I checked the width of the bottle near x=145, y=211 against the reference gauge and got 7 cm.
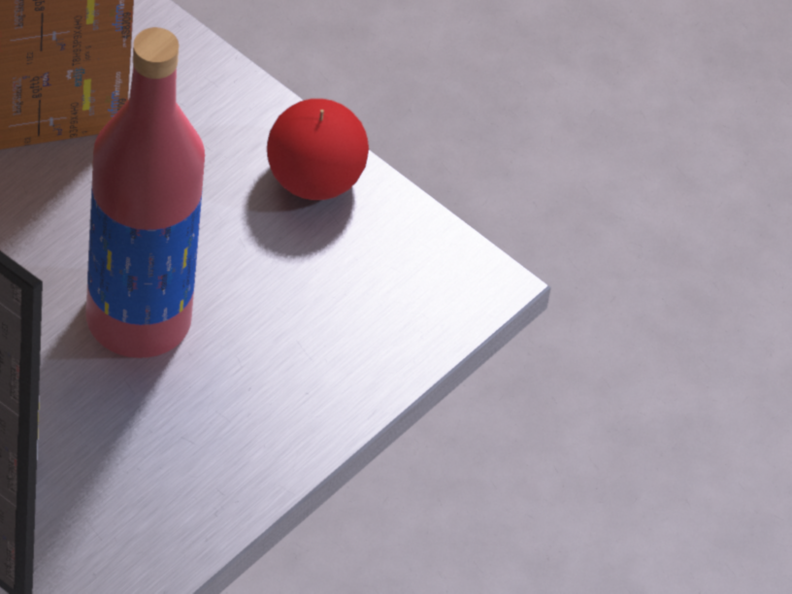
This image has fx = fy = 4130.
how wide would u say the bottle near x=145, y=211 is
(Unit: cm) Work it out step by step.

Actual size = 7.0 cm (your figure)
So the width is 7.0 cm.
